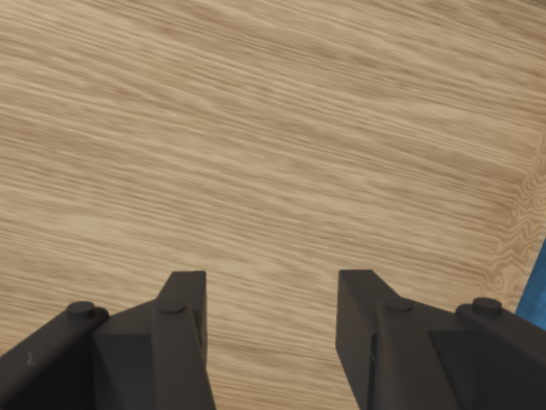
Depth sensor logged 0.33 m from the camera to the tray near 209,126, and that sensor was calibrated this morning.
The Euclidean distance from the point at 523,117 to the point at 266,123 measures 0.16 m.
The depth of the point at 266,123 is 0.33 m.
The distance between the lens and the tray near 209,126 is 0.33 m.
